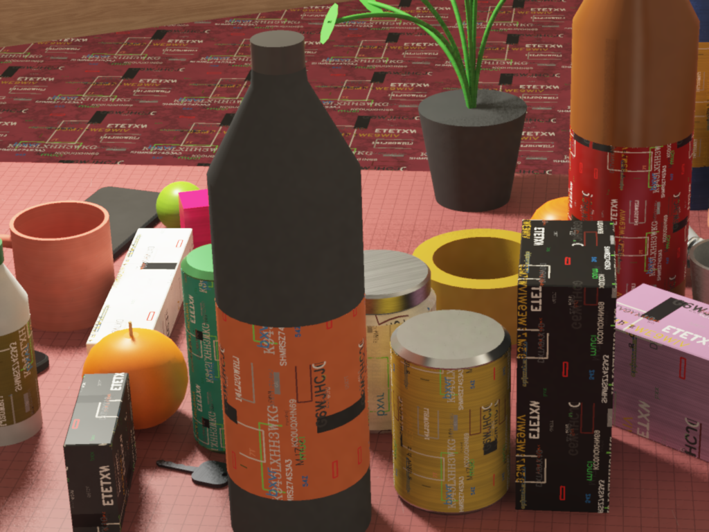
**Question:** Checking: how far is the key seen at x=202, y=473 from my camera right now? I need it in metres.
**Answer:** 1.159

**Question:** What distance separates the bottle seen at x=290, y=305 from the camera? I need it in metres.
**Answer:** 1.004

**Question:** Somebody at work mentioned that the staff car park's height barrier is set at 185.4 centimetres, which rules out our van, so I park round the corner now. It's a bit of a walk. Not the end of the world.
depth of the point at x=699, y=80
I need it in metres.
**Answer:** 1.476

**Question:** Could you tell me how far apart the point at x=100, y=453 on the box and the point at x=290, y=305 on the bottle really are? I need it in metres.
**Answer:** 0.166

